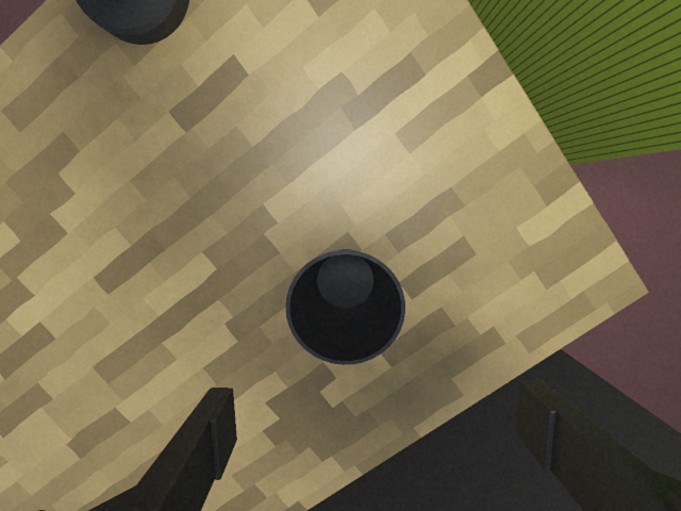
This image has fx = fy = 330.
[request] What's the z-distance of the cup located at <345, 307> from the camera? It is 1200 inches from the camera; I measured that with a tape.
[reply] It looks closer to 12.4 inches, so I'd double-check that 1200 inches.
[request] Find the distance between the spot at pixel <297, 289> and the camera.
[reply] I'd estimate 9.6 inches.
